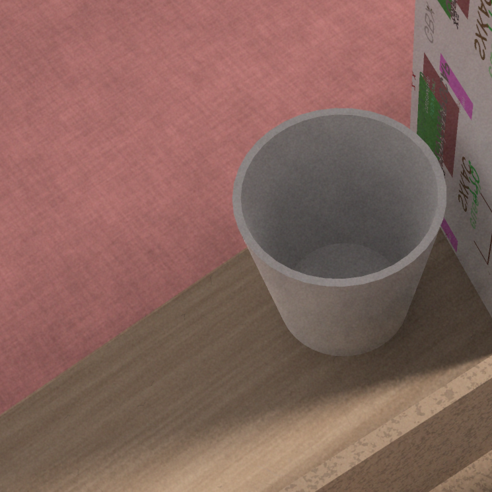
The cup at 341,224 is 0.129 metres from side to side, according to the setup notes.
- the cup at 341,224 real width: 0.129 metres
